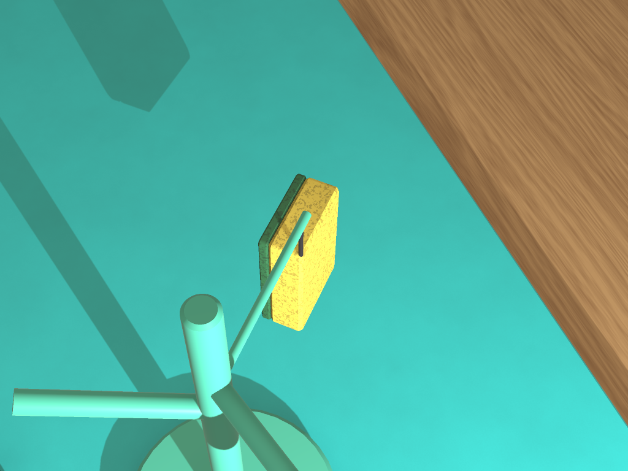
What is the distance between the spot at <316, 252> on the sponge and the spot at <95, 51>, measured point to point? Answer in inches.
14.8 inches
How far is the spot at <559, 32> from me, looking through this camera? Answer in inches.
67.9 inches
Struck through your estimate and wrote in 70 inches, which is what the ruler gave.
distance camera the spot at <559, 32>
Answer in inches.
70 inches
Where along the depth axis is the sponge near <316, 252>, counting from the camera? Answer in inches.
22.8 inches
